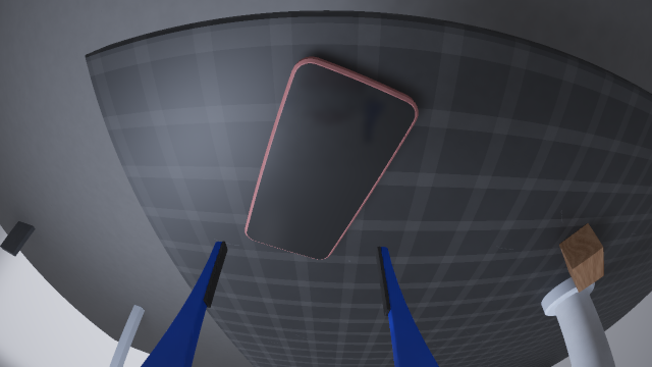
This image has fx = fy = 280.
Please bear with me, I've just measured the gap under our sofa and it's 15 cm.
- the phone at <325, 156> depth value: 15.8 cm
